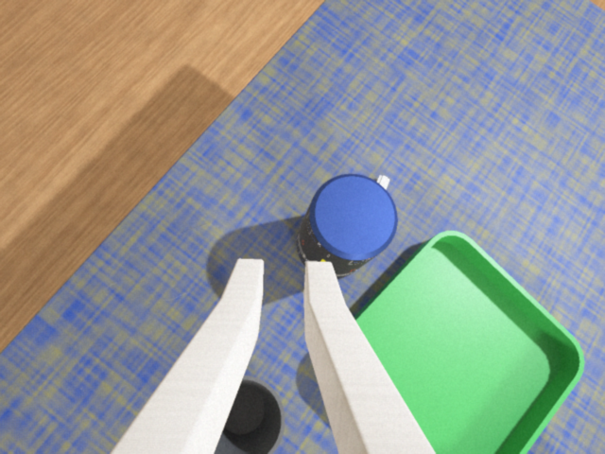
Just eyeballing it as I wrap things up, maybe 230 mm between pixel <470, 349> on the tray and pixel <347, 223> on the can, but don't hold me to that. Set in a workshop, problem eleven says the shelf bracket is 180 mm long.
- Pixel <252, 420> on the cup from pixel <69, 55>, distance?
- 1216 mm.
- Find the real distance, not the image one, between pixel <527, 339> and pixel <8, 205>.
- 1179 mm.
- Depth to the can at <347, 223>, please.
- 372 mm.
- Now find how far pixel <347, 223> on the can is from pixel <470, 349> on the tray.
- 207 mm.
